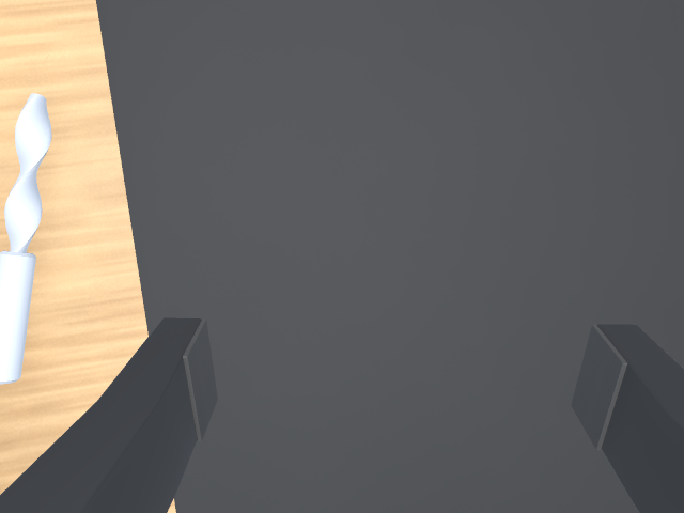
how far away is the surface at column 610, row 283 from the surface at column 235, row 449 roughly 17.5 cm
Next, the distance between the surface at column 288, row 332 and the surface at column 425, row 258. roughly 6.6 cm
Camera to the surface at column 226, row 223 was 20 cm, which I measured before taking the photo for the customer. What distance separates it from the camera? 20 cm
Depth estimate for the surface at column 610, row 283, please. roughly 21.8 cm
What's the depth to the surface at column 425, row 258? roughly 20.9 cm
